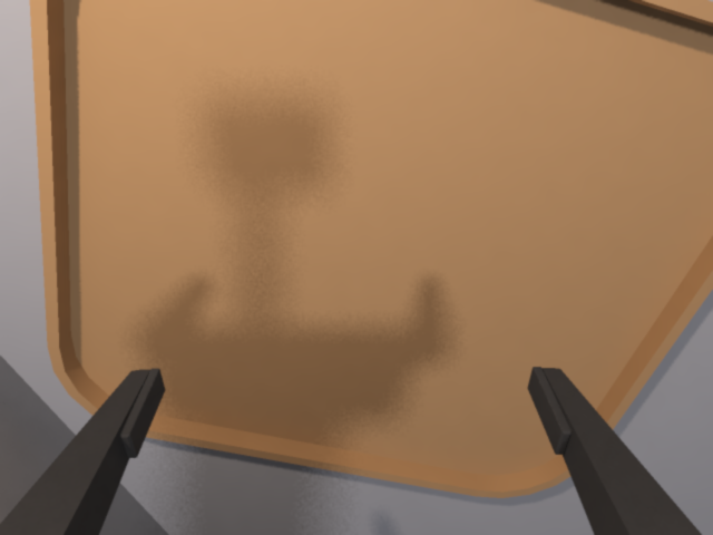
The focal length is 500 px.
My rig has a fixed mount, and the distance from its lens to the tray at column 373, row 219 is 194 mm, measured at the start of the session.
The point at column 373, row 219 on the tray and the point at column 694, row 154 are 117 mm apart.
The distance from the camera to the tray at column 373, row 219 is 194 mm.
